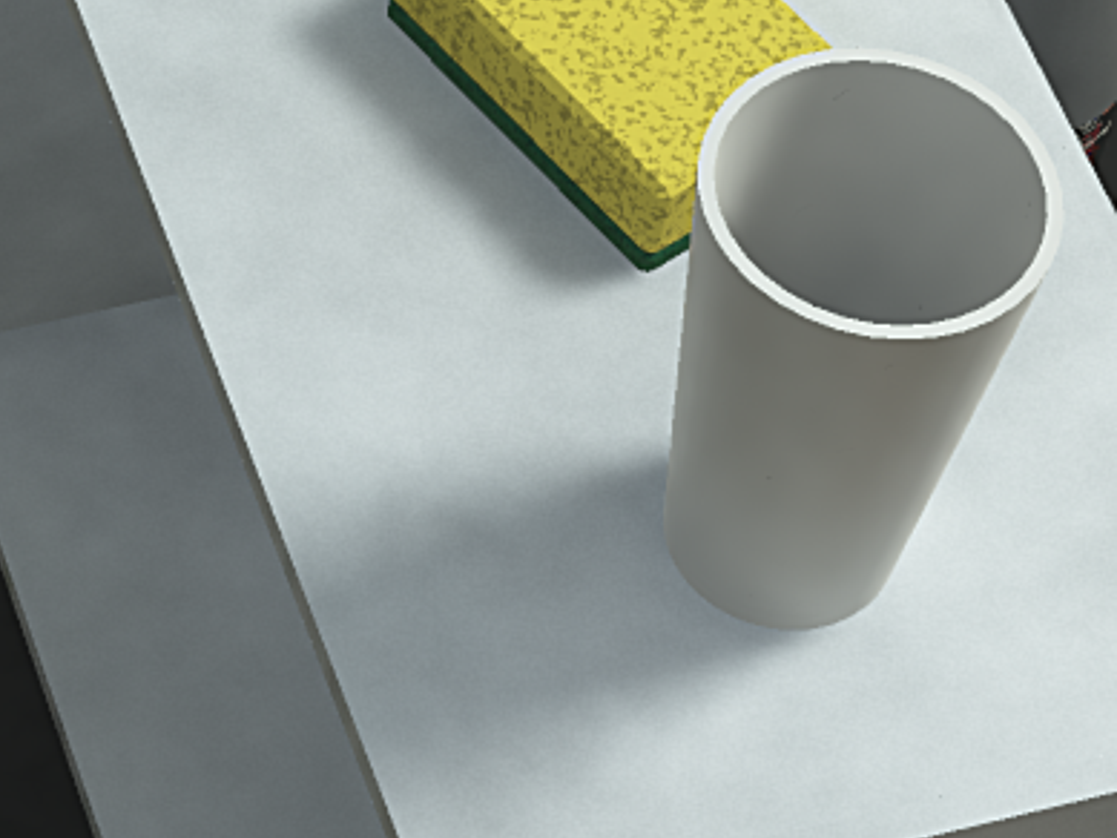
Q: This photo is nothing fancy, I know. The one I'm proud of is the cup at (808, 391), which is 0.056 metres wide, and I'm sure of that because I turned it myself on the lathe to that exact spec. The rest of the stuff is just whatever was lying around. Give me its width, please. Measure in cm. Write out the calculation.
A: Physical span = 5.6 cm, as given
No estimate is needed, so the answer is 5.6 cm.
